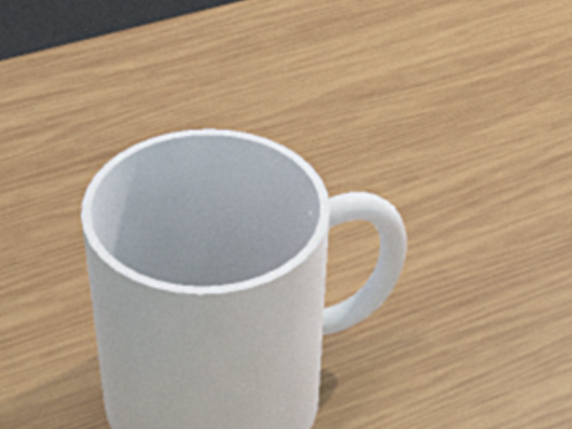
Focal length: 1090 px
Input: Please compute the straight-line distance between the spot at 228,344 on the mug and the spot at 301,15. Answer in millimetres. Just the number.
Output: 338
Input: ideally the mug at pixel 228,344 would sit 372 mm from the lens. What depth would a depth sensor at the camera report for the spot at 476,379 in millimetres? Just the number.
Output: 448
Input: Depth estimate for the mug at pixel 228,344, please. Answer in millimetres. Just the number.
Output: 359
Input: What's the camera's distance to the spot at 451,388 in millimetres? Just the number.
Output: 444
